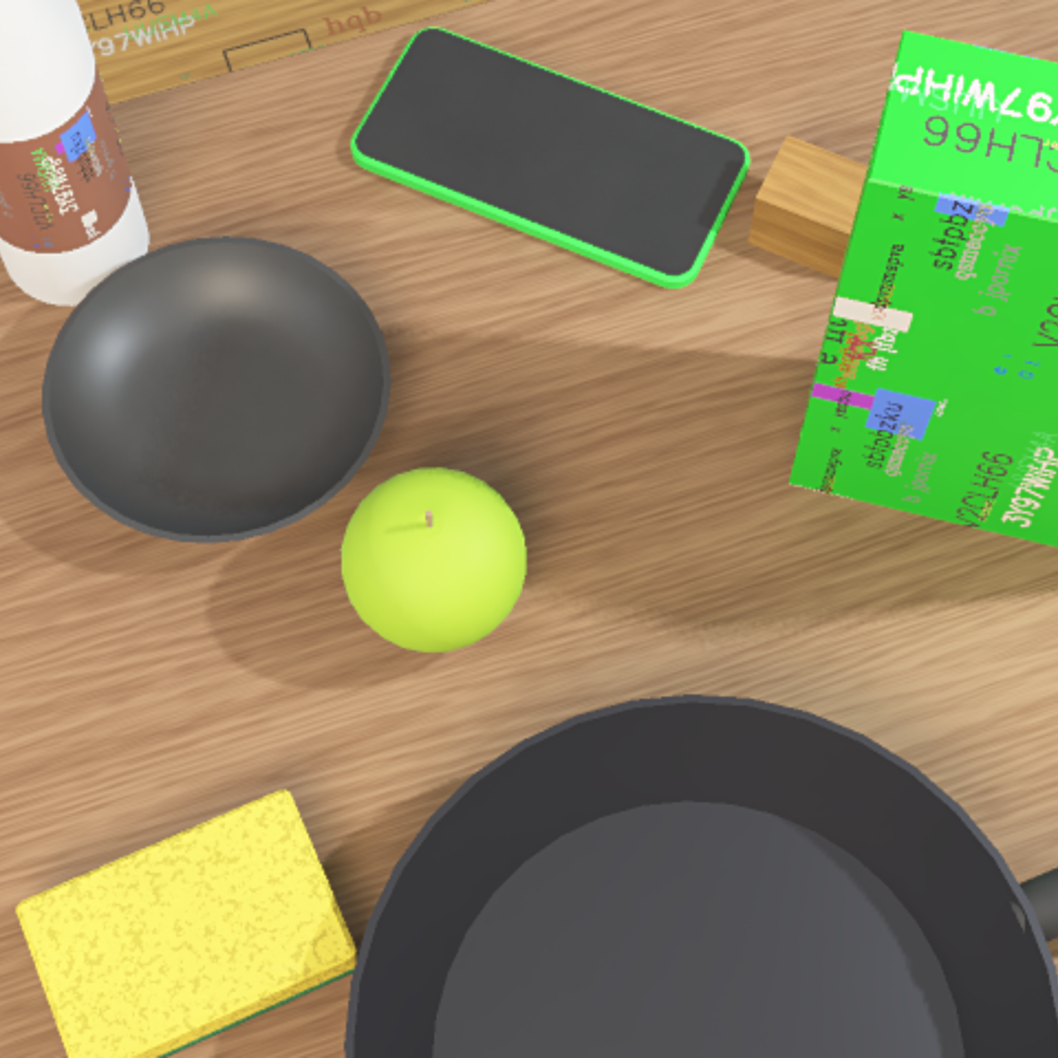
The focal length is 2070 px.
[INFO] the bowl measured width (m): 0.134
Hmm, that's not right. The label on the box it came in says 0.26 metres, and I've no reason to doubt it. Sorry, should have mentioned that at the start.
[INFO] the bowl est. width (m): 0.26
